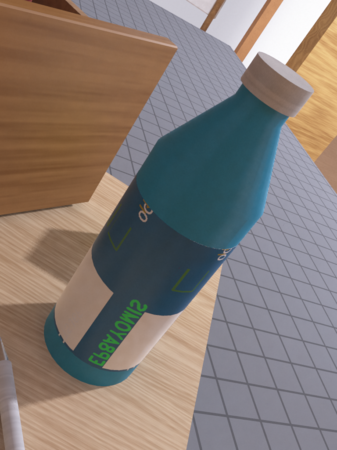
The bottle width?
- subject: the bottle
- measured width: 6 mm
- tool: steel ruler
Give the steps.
6 mm can't be right, so I'll go by the picture.
Depth ≈ 25.3 cm
Endpoints: (131, 181), (225, 259)
Size in the image = √((225 - 131)² + (259 - 181)²) = 122 px
Focal length ≈ 510 px
Real size = depth · size in the image / focal length = 25.3 · 122 / 510 = 6.1 cm
